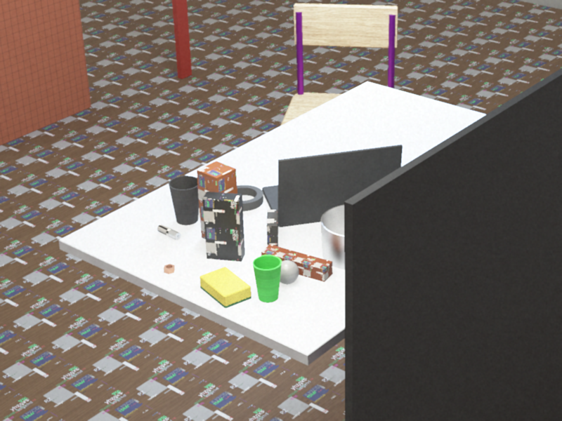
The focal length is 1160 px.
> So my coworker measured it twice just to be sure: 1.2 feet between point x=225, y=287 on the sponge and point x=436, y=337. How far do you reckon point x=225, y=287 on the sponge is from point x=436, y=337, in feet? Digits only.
1.2
